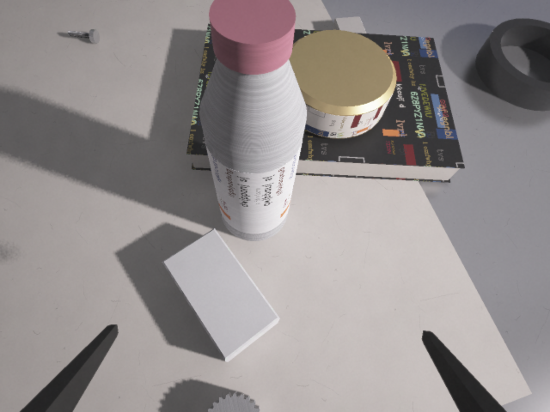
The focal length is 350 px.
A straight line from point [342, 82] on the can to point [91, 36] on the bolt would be 24 centimeters long.
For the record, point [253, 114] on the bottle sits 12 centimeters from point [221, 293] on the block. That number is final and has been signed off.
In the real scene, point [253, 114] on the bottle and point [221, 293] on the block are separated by 12 centimeters, point to point.
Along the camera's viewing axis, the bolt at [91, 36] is 33 centimeters out.
